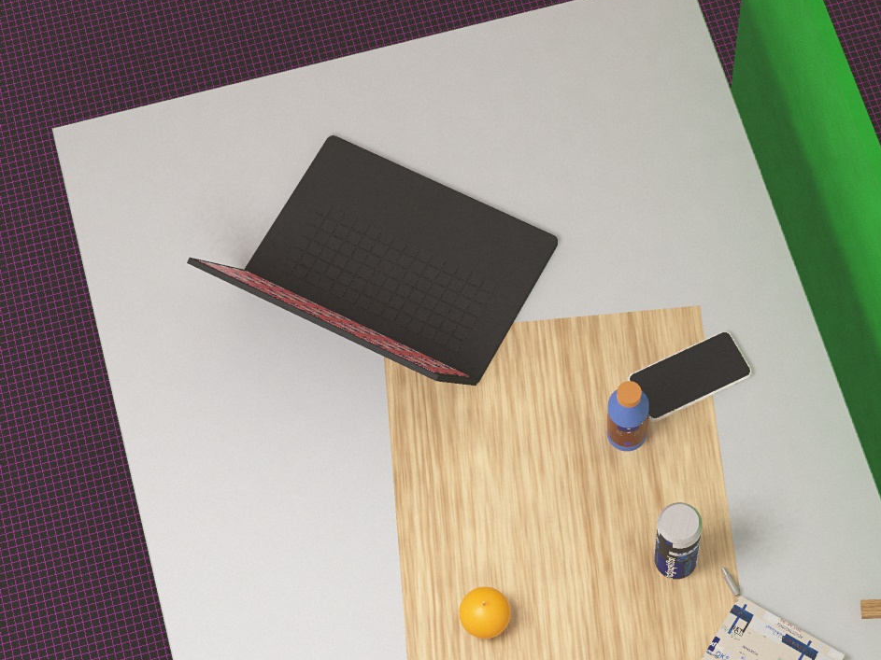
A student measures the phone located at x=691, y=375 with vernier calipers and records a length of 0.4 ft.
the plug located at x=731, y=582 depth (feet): 9.3
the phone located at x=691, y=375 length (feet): 0.4
